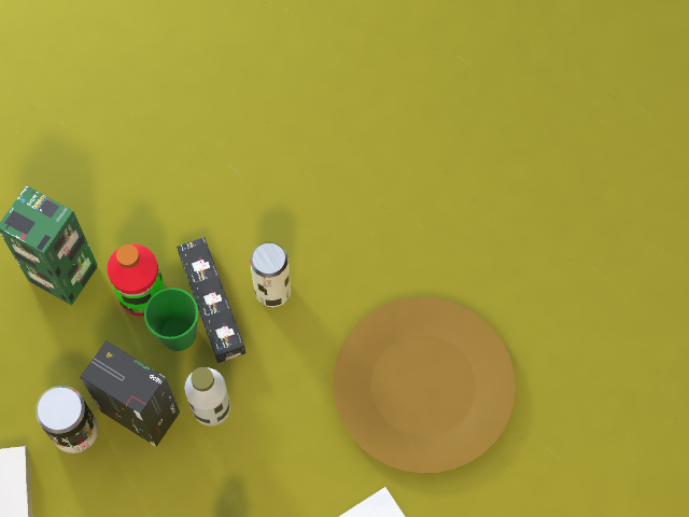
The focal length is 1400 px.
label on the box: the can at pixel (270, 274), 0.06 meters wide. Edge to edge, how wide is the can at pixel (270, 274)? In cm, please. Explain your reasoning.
True size = 6.0 cm, as given
There's nothing to calculate: the width is 6.0 cm.
